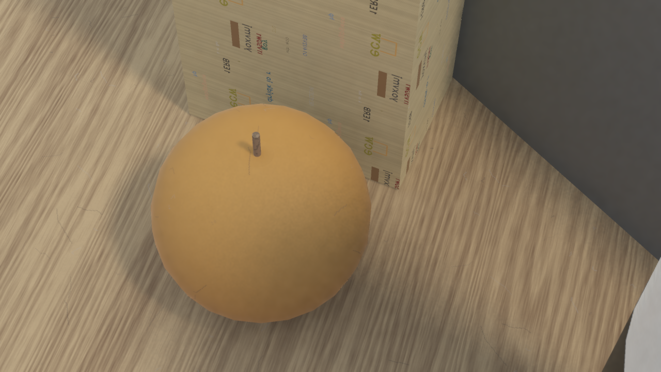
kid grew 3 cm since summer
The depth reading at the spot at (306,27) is 37.7 cm.
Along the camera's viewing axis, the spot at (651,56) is 35.7 cm out.
